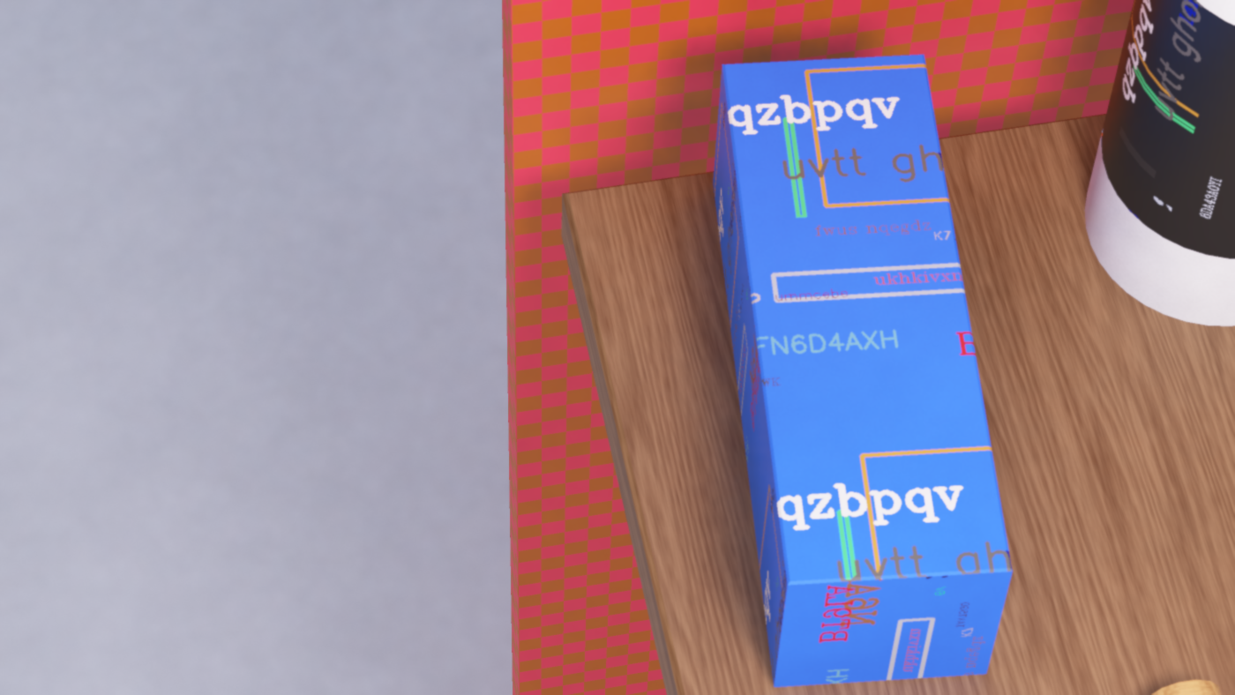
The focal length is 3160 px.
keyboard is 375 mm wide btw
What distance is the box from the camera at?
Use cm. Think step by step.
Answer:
True size ≈ 21.2 cm
Edge pixels: (824, 59), (899, 678)
Size in pixels = √((899 - 824)² + (678 - 59)²) = 624 px
Depth = focal length · true size / size in pixels = 3160 · 21.2 / 624 = 107.4 cm
